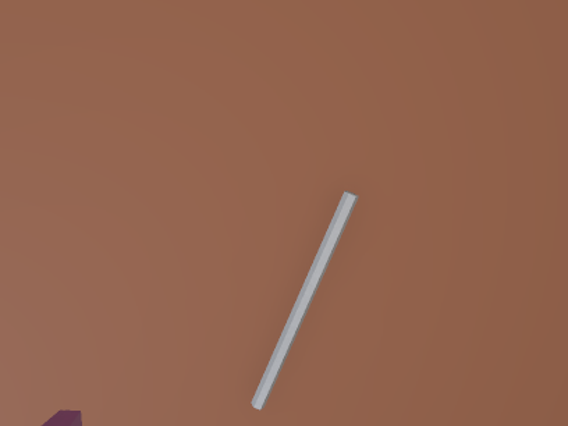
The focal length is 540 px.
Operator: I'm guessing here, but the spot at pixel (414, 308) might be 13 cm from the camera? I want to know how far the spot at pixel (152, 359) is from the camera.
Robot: 17.1 cm.
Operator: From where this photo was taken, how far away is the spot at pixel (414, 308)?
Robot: 16.7 cm.
